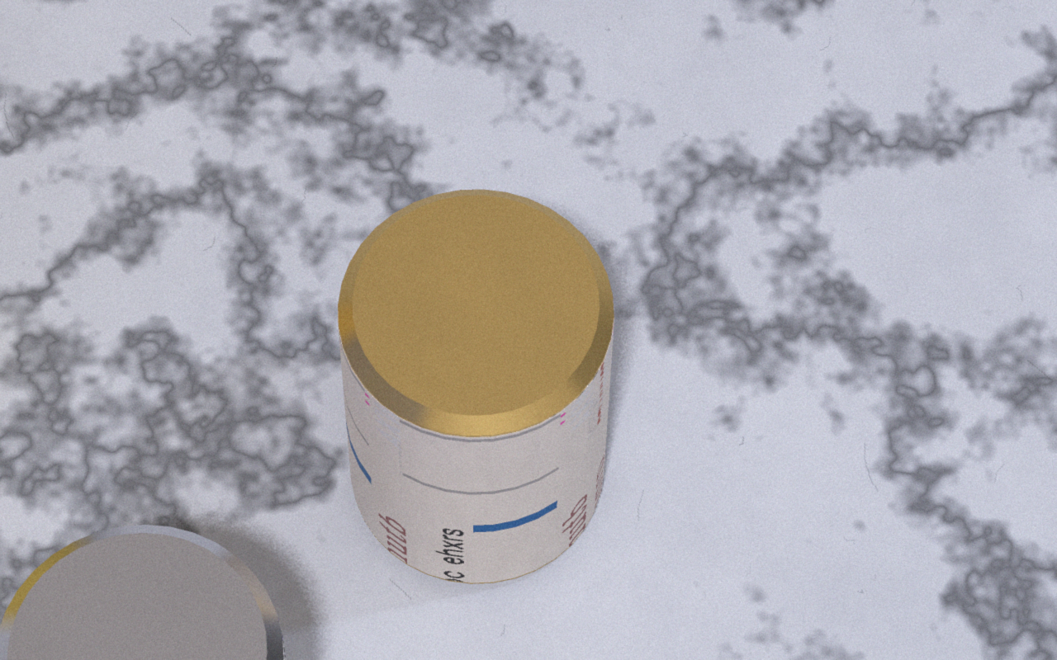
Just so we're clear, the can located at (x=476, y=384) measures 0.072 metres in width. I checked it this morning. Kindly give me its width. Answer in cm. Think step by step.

Real size = 7.2 cm (as stated)
There's nothing to calculate: the width is 7.2 cm.
